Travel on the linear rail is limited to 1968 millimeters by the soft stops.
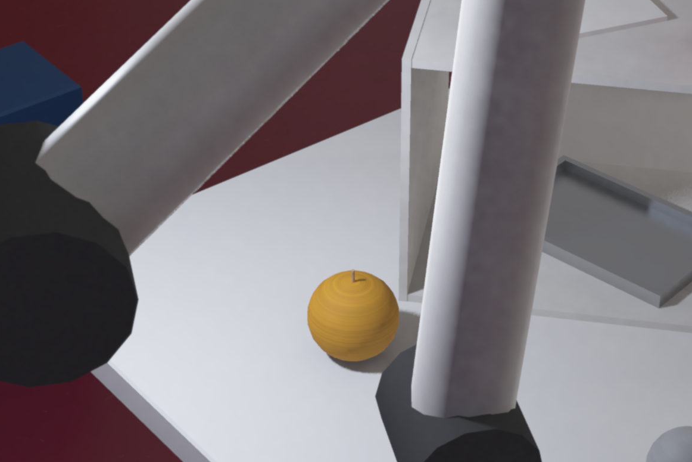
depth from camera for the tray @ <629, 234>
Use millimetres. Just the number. 1444
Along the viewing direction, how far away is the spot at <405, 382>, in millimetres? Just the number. 1094
